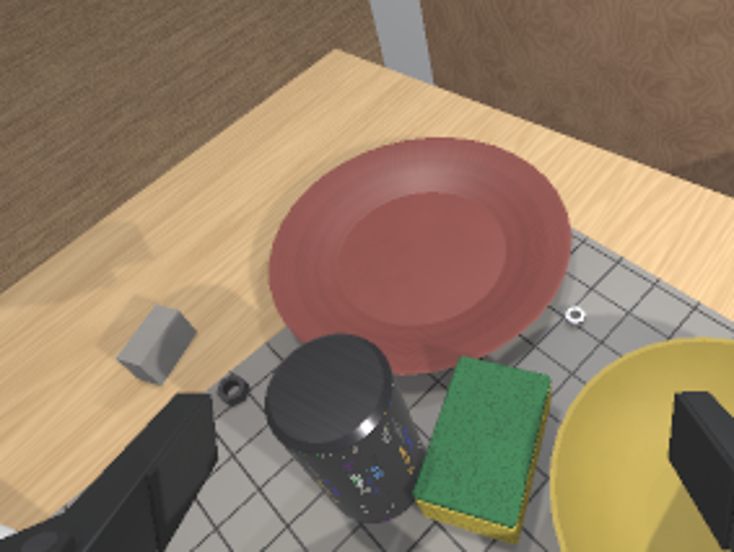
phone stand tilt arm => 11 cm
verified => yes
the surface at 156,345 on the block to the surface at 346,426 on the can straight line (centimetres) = 23
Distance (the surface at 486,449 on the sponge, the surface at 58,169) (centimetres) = 218.6
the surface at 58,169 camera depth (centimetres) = 219
